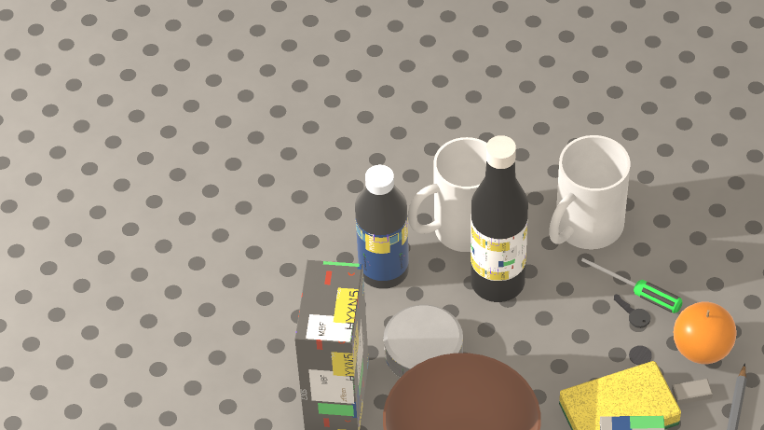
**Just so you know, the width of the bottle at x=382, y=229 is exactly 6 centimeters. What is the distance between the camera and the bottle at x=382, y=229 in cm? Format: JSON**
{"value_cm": 257}

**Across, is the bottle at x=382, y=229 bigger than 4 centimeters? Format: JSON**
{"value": true}

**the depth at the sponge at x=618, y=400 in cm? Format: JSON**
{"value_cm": 254}

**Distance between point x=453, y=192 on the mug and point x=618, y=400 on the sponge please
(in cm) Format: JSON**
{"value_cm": 31}

